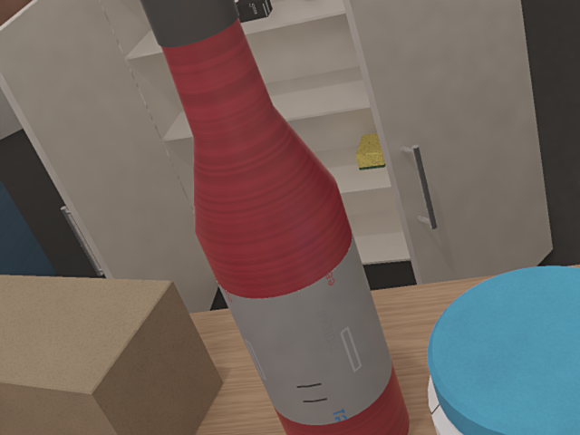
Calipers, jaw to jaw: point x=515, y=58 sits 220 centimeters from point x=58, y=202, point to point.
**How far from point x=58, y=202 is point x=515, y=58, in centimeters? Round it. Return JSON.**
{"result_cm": 220}

